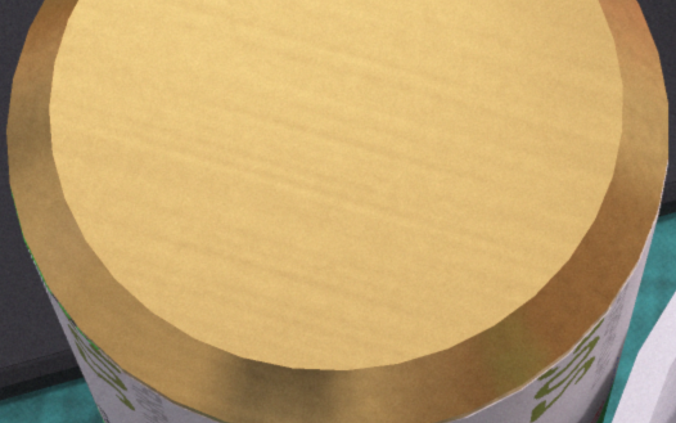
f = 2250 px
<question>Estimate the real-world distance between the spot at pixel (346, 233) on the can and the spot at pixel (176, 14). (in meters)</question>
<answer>about 0.02 metres</answer>
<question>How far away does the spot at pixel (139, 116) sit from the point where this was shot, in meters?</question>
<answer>about 0.18 metres</answer>
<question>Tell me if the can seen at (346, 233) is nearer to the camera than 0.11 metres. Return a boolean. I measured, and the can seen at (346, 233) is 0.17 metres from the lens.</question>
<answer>false</answer>
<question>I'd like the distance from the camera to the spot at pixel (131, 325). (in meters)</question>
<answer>about 0.17 metres</answer>
